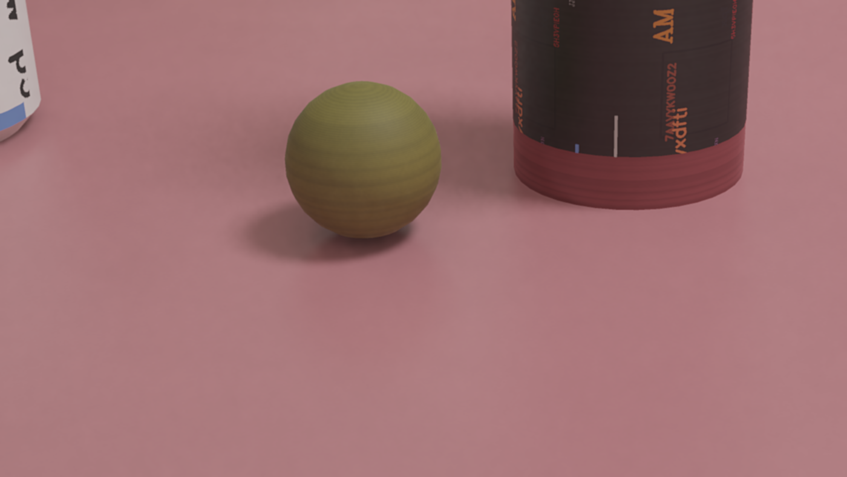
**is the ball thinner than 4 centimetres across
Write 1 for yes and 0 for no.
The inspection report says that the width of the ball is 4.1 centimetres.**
0

